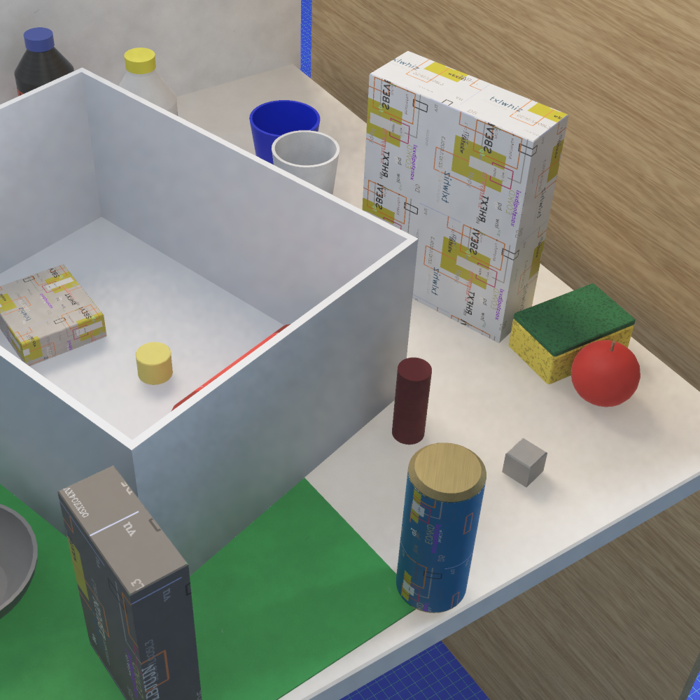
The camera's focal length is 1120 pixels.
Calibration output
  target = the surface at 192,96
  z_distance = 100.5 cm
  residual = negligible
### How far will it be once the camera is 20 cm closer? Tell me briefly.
It works out to 80.5 cm.

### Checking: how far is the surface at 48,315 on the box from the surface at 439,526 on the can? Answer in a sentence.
The direct distance between the surface at 48,315 on the box and the surface at 439,526 on the can works out to 32.8 cm.

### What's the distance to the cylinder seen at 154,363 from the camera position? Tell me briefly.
The cylinder seen at 154,363 sits 71.4 cm from the camera.

